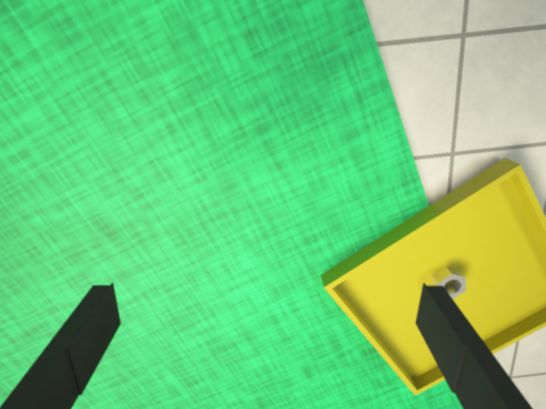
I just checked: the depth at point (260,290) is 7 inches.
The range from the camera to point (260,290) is 7 inches.
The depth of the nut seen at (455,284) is 6.9 inches.
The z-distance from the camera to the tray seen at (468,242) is 6.6 inches.
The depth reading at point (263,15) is 5.1 inches.
